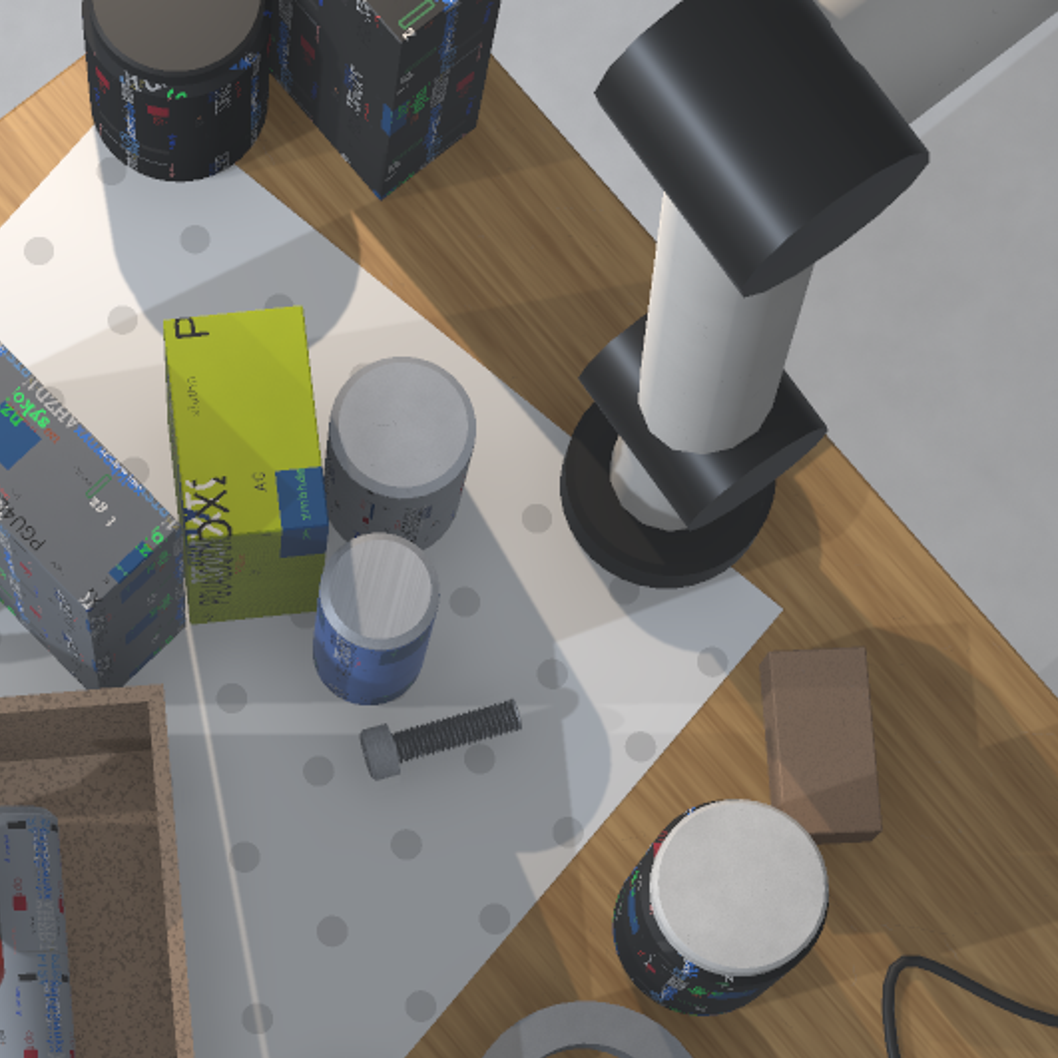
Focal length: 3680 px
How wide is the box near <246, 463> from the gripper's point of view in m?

0.06 metres

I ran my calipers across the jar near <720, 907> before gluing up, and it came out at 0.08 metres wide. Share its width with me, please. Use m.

0.08 metres

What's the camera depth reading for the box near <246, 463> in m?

1.6 metres

